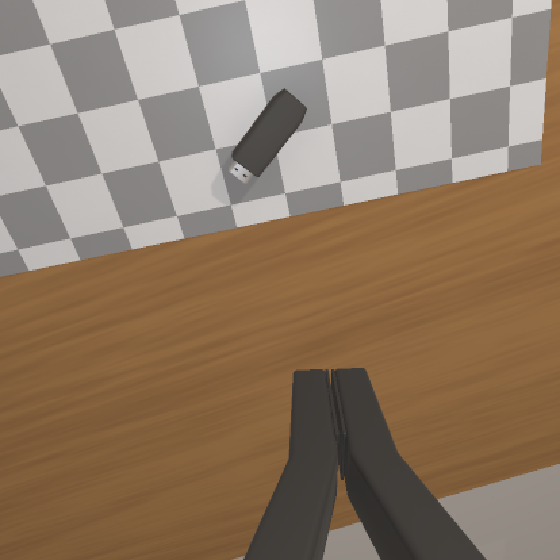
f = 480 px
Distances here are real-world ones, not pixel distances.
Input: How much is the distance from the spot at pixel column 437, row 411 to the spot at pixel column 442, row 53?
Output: approximately 24 centimetres
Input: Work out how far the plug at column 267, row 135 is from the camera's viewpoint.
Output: approximately 24 centimetres
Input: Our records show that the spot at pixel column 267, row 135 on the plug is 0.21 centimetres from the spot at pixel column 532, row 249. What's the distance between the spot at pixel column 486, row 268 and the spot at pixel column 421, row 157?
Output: approximately 9 centimetres
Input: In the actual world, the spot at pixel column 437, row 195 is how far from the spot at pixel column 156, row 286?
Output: approximately 17 centimetres
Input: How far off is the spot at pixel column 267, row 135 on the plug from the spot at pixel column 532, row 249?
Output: That 0.21 centimetres doesn't fit this picture. I'd estimate 18 centimetres.
